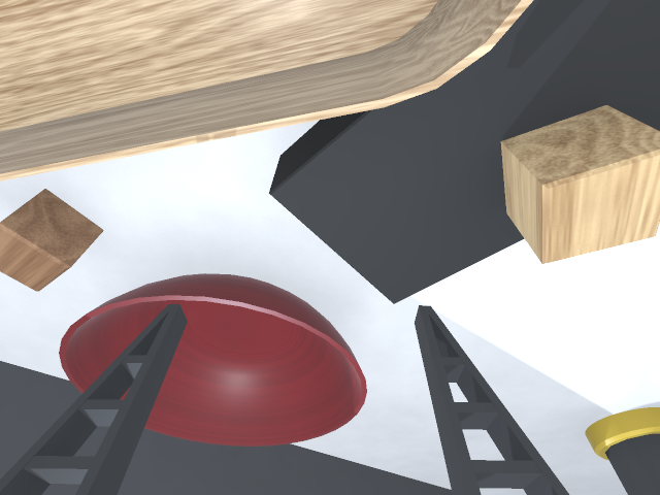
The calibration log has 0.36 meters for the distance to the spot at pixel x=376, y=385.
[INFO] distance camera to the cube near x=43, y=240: 0.19 meters
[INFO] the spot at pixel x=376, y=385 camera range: 0.36 meters
